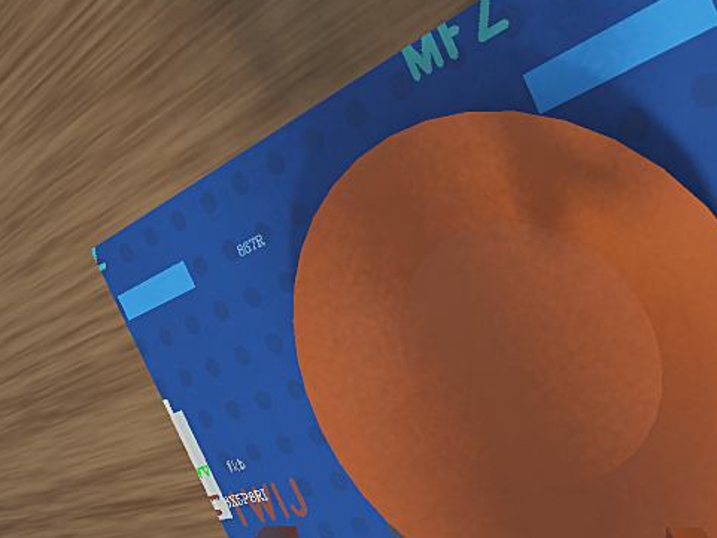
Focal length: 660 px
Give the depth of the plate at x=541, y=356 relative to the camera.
0.216 m
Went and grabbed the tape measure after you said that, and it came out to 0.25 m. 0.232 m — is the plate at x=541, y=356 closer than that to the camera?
no
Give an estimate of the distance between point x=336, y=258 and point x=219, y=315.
0.106 m
